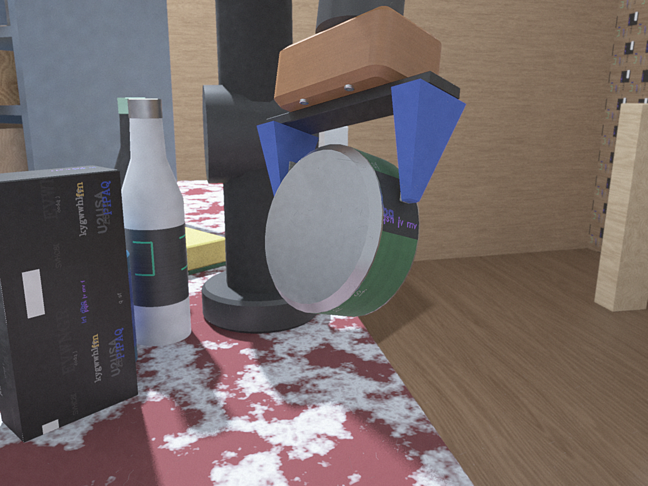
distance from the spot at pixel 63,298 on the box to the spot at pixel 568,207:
425.2cm
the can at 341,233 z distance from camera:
26.4cm
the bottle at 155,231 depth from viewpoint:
52.1cm
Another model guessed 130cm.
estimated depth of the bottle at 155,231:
52.1cm
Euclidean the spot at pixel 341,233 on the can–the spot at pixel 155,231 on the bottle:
30.5cm
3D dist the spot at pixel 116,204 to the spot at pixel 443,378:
206cm
